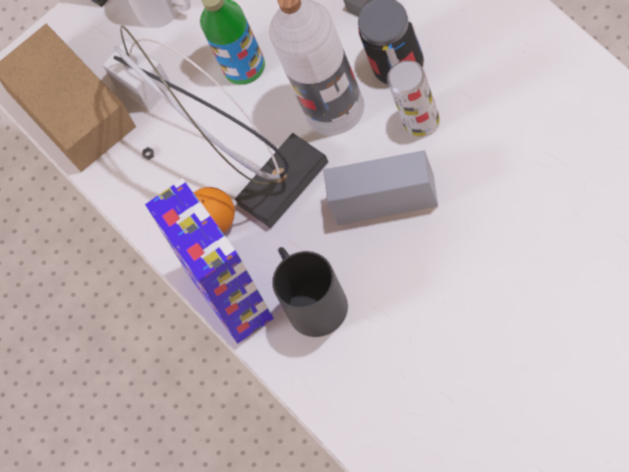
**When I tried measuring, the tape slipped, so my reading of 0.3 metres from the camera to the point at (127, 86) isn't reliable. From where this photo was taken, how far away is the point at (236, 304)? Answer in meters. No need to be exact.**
3.3

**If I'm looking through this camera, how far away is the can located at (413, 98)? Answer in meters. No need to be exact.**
3.4

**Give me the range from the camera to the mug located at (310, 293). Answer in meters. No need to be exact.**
3.4

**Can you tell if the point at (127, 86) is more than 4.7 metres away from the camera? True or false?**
false

